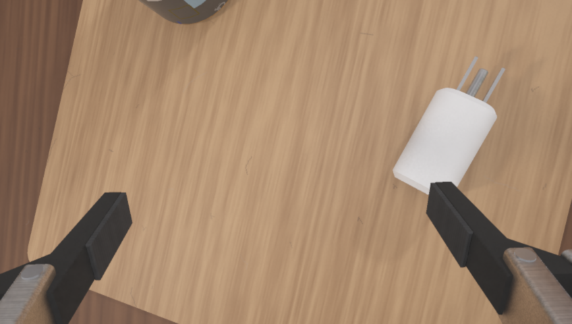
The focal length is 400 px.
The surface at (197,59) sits 25.2 centimeters from the camera.
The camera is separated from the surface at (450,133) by 18 centimeters.
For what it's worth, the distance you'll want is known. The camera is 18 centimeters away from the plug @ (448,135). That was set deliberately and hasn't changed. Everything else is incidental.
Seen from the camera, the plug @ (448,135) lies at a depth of 18 centimeters.
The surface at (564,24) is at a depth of 19.8 centimeters.
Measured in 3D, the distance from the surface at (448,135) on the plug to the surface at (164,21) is 18.6 centimeters.
